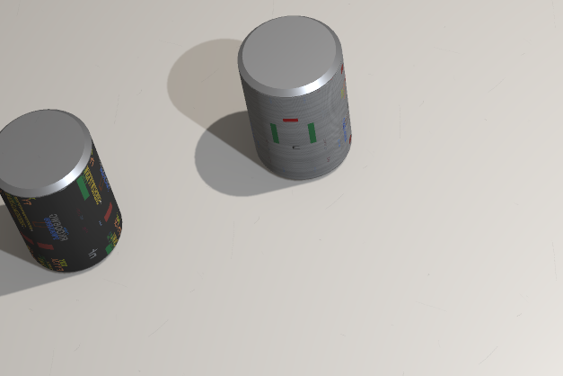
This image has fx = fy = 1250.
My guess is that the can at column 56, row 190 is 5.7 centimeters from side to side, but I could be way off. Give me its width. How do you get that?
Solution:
Distance from the camera: about 87.0 cm
Endpoints: (8, 210), (104, 172)
Size in the image = sqrt((104 - 8)^2 + (210 - 172)^2) = 103 px
Physical size = distance from the camera * size in the image / focal length = 87.0 * 103 / 1250 = 7.2 cm
